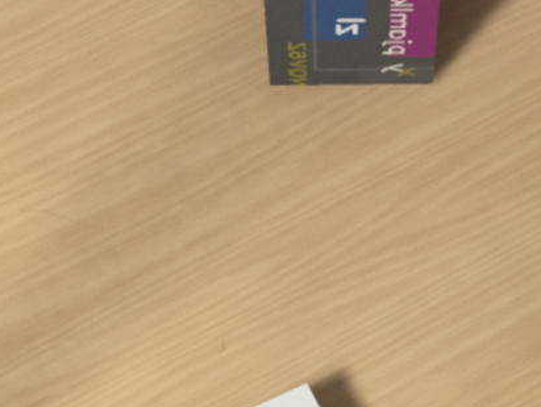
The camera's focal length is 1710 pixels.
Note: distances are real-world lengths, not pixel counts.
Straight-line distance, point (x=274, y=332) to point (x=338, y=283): 4 centimetres.
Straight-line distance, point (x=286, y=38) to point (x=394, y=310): 13 centimetres.
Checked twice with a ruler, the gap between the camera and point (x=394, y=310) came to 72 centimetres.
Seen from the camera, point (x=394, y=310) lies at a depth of 72 centimetres.
